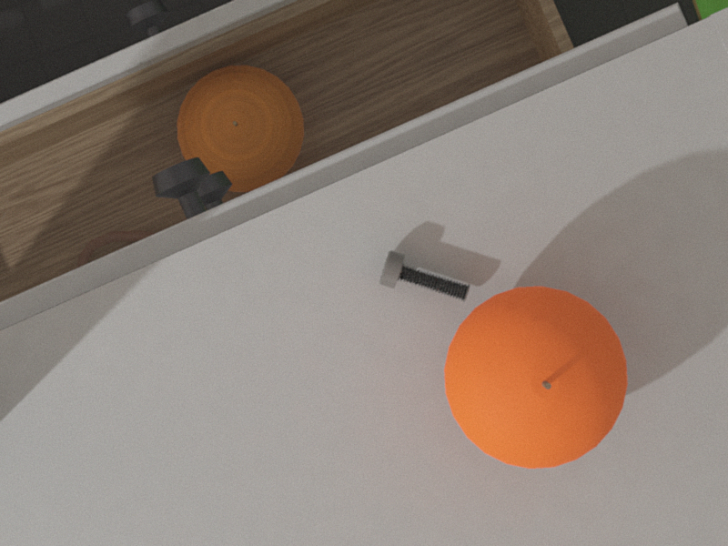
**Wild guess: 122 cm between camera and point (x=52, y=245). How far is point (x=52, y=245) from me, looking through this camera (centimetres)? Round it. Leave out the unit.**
104

